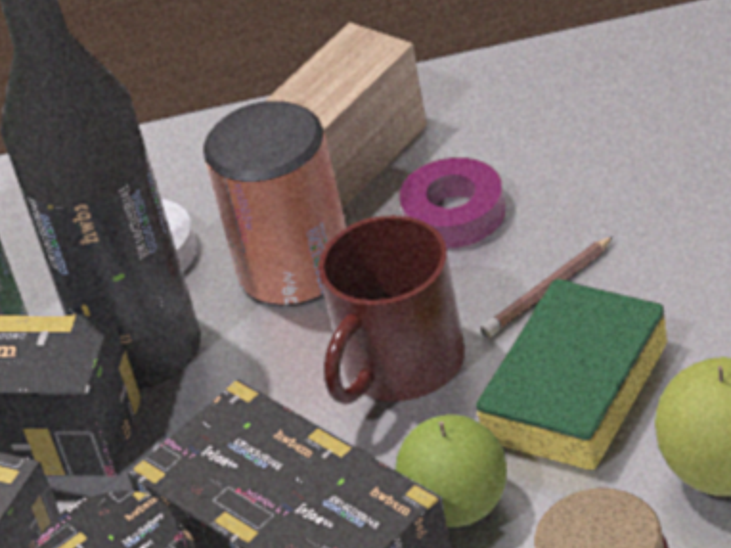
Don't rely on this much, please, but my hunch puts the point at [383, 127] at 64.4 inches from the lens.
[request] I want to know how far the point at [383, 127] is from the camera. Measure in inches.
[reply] In camera coordinates, the point at [383, 127] has a depth of 59 inches.
